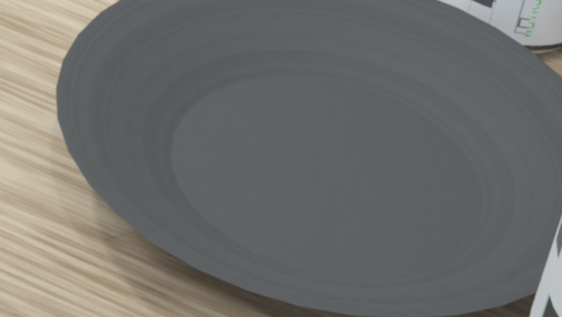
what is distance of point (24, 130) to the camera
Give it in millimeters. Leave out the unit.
753

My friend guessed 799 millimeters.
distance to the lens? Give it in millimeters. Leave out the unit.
753

